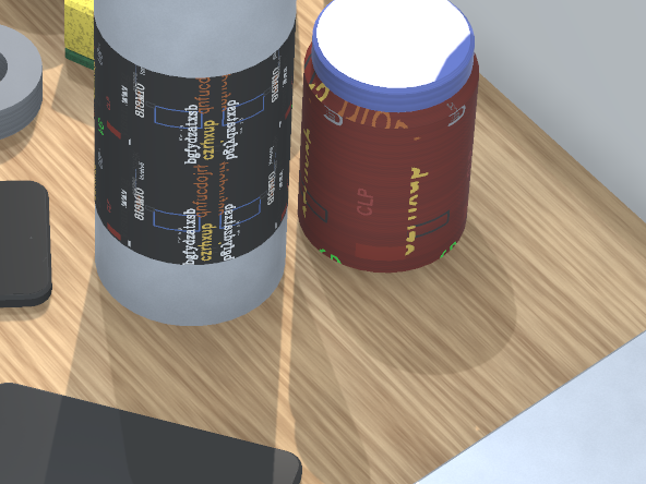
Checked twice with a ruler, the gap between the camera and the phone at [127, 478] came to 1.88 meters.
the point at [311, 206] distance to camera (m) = 1.98
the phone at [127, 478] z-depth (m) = 1.88
